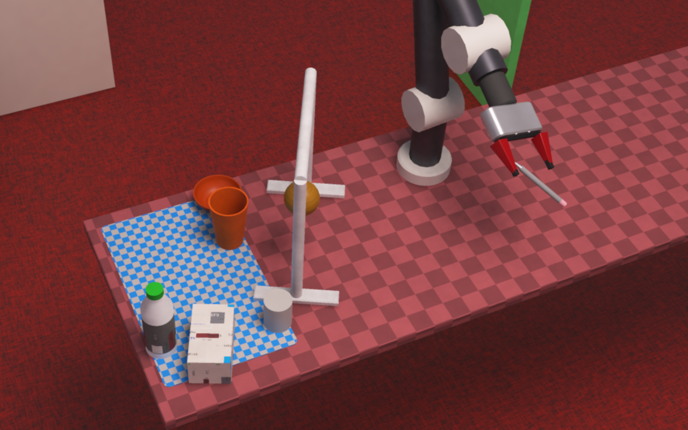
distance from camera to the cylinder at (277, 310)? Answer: Roughly 1.92 m.
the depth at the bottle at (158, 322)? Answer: Looks like 1.83 m.
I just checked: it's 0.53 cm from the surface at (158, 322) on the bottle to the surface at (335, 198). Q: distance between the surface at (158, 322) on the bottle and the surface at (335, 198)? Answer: 0.53 cm can't be right. It looks like about 0.53 m.
